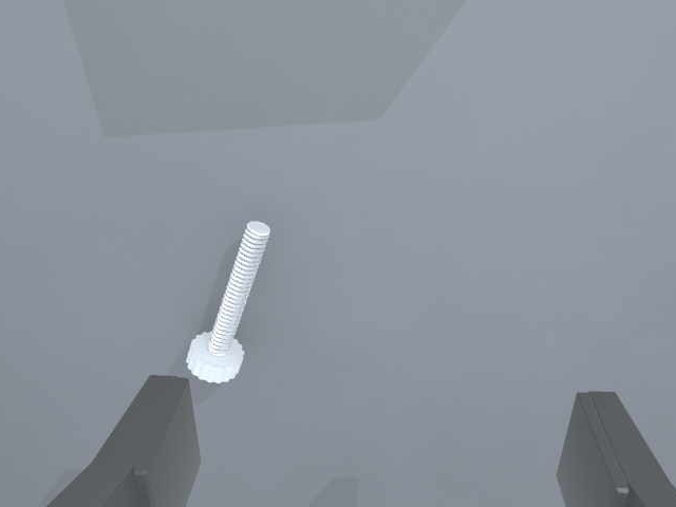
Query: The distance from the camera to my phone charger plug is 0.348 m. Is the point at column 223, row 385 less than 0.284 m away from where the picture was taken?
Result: Yes.
